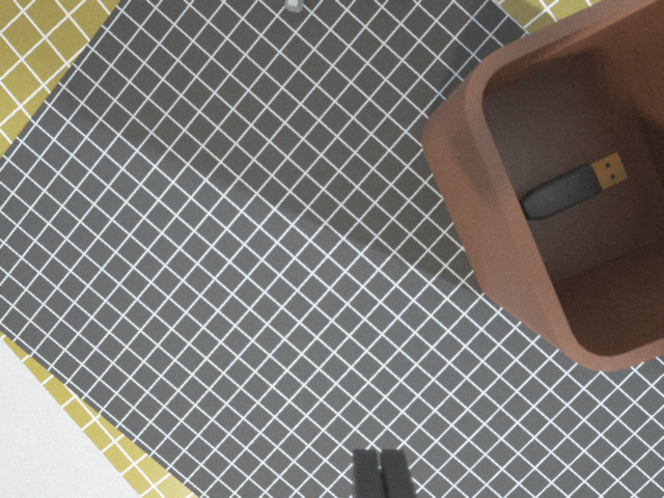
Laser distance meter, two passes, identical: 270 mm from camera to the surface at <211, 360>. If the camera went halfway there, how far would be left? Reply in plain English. It works out to 135 mm.
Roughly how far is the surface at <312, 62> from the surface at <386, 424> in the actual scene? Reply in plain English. Straight line: 206 mm.
